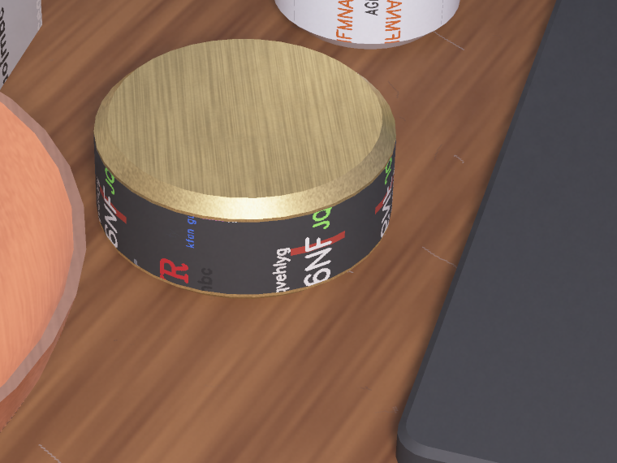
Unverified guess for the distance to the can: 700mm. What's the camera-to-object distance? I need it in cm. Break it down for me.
Real size ≈ 8.3 cm
Opposite edges: (95, 168), (394, 168)
Apparent size = 394 - 95 = 299 px
Focal length ≈ 2110 px
Depth = focal length * real size / apparent size = 2110 * 8.3 / 299 = 58.6 cm
